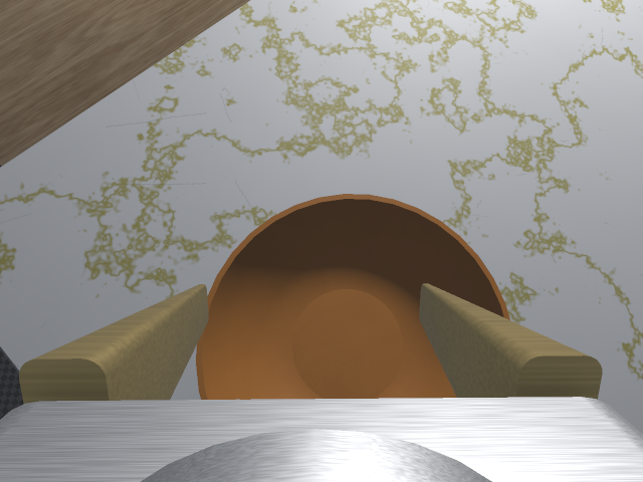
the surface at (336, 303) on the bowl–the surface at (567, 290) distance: 0.16m
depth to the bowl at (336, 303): 0.251m
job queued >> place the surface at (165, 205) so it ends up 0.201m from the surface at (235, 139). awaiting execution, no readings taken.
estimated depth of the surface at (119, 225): 0.257m
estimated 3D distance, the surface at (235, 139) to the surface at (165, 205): 0.067m
